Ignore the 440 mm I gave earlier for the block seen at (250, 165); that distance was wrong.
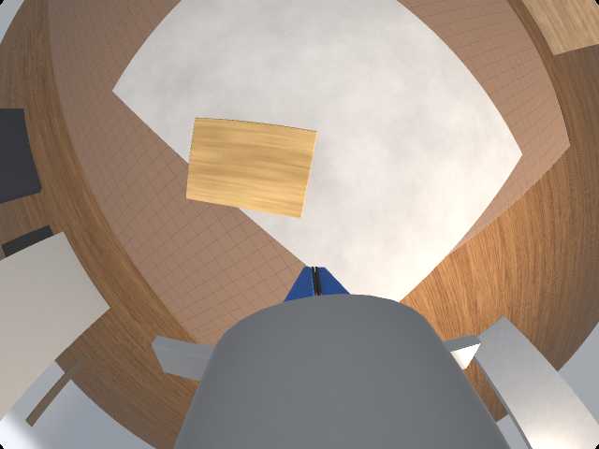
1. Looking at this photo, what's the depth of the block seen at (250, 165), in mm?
146 mm
